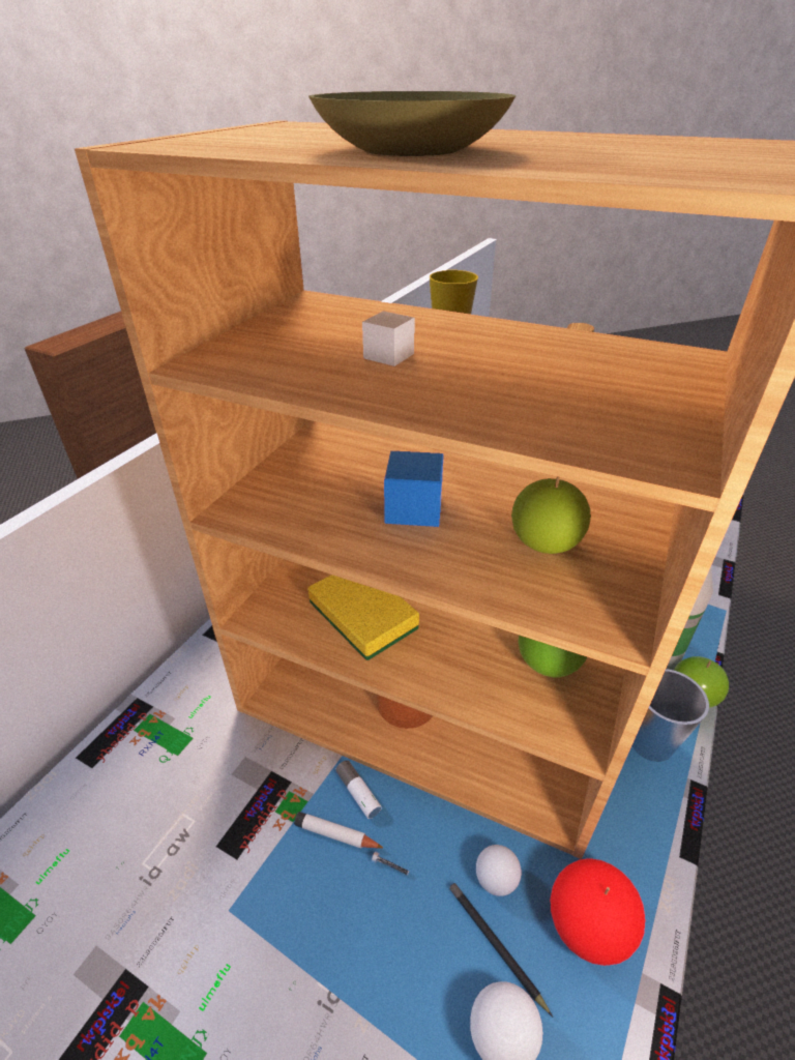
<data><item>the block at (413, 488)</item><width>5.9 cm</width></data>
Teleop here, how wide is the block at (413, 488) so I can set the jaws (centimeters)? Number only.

5.9

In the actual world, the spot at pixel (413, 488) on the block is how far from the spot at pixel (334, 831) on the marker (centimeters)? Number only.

42.9

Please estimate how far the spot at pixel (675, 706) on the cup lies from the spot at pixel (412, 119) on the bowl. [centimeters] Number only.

75.4

